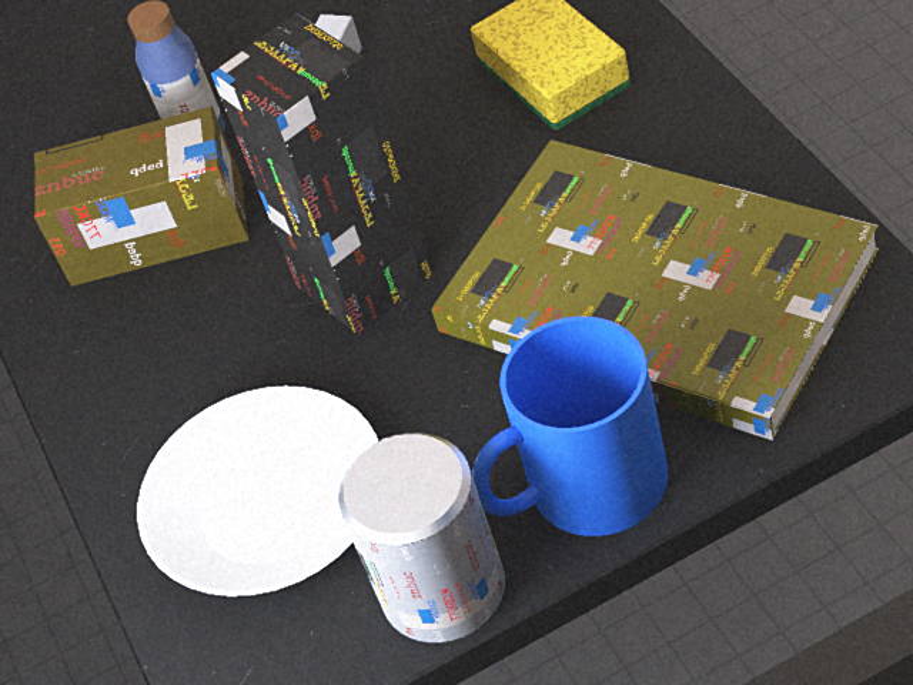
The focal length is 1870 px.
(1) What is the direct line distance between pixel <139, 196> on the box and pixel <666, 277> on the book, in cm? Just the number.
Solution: 36.4
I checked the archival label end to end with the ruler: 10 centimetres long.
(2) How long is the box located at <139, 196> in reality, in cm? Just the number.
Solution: 14.6
